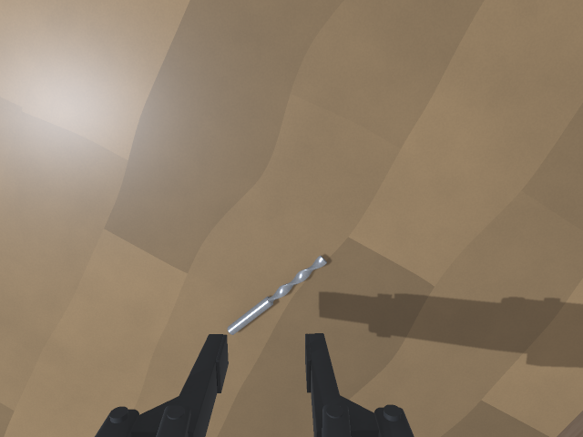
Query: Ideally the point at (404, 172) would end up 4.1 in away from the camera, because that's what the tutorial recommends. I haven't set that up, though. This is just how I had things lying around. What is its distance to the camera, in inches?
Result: 7 in
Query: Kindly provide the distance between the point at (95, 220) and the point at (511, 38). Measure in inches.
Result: 7.8 in
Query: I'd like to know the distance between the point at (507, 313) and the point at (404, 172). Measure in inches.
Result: 3.3 in
